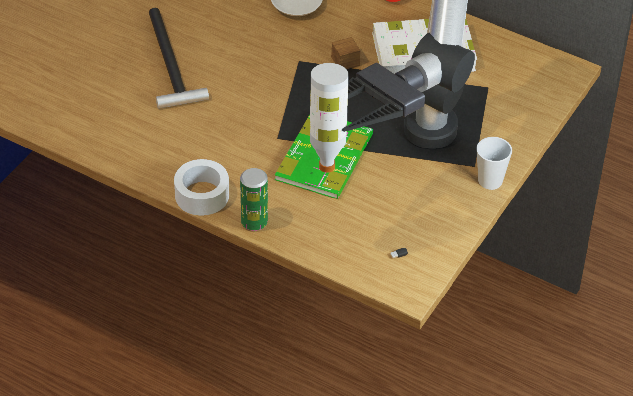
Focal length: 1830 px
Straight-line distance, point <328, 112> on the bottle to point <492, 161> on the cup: 0.49 m.
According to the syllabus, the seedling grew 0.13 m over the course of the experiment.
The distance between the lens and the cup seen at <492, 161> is 3.68 m.
